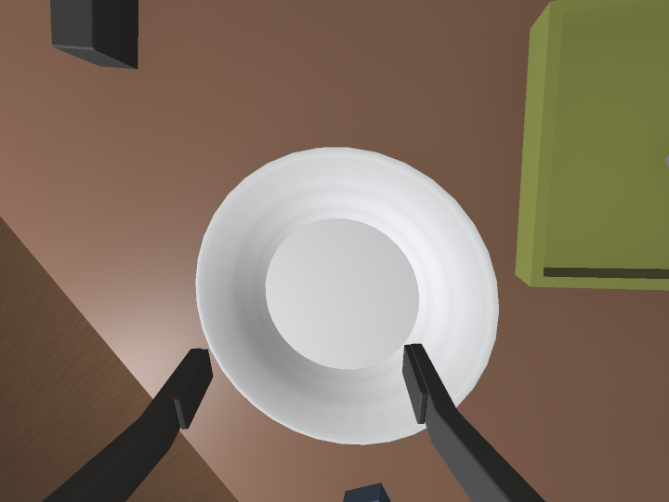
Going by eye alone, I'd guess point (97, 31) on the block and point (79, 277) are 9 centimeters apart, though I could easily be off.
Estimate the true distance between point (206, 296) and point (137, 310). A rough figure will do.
8 centimeters
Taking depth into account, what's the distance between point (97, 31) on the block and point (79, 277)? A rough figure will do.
16 centimeters
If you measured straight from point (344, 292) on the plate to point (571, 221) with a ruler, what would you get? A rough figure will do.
12 centimeters
